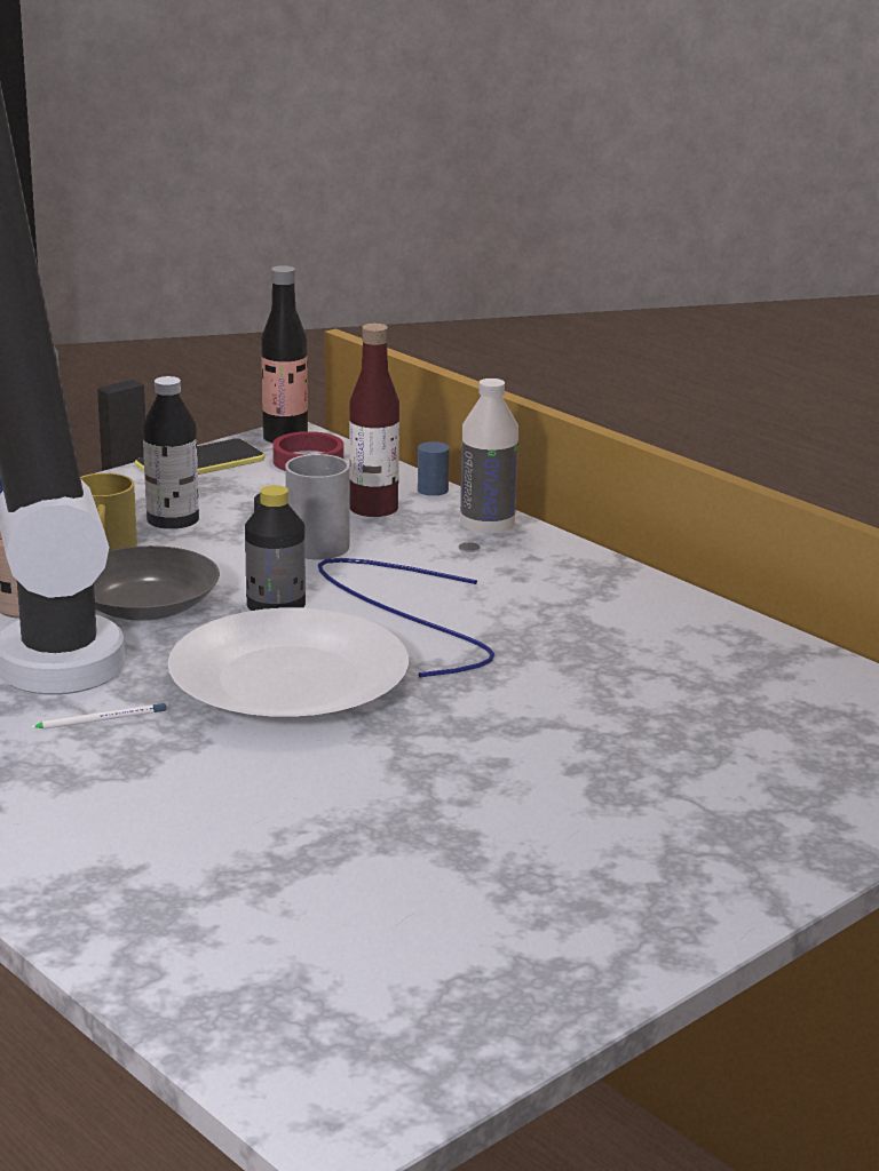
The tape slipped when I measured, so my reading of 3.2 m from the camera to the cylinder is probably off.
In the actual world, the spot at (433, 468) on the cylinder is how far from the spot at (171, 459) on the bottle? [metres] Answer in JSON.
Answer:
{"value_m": 0.33}
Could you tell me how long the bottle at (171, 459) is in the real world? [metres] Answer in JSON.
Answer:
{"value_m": 0.18}
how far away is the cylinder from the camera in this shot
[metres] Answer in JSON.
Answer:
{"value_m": 2.46}
